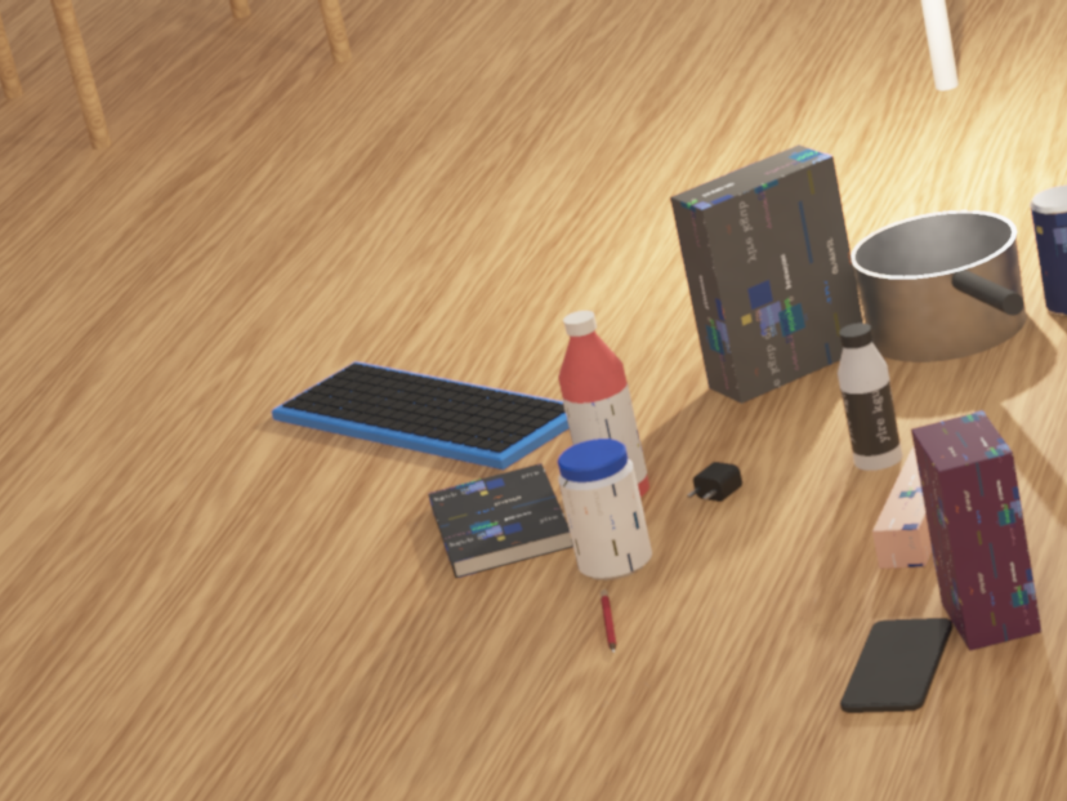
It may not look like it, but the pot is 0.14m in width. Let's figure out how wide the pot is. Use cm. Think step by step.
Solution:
Real span = 14.0 cm, as given
No estimate is needed, so the answer is 14.0 cm.
